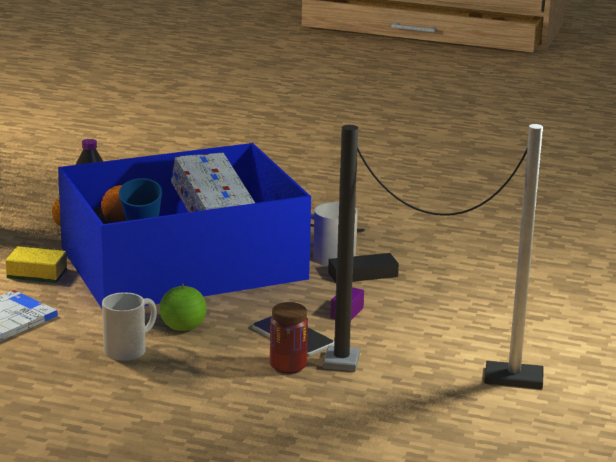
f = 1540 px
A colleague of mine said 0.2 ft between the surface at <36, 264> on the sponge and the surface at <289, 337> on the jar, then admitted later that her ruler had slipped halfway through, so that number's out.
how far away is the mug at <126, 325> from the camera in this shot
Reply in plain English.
Maybe 8.4 ft.
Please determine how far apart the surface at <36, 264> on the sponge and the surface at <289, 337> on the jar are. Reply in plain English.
roughly 1.9 ft
